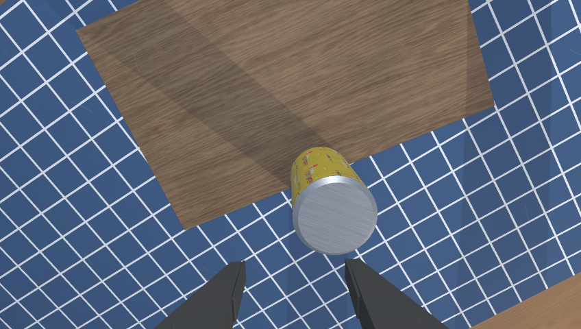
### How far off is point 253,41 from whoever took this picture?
32.7 centimeters

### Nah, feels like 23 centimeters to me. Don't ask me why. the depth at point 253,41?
32.7 centimeters

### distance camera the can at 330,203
24.1 centimeters

